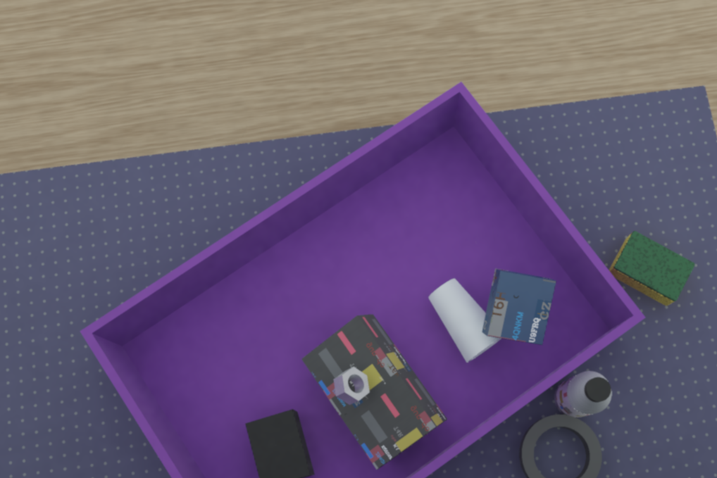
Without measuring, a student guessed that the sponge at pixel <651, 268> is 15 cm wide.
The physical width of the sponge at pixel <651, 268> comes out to 7 cm.
